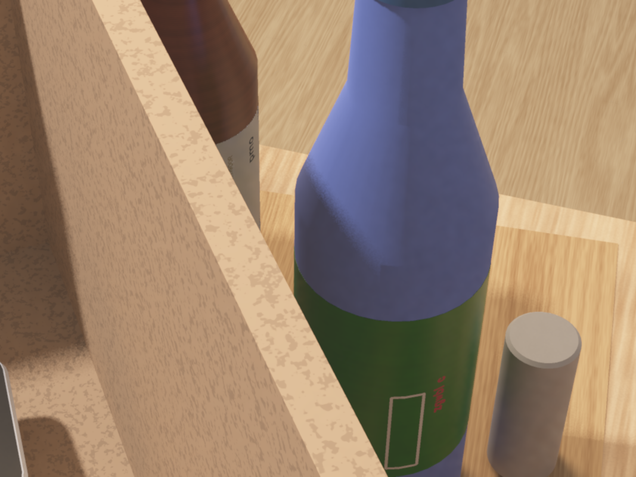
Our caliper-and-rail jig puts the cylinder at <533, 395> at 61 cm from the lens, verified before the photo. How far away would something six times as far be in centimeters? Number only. 366
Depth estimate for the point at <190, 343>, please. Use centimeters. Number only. 42.6
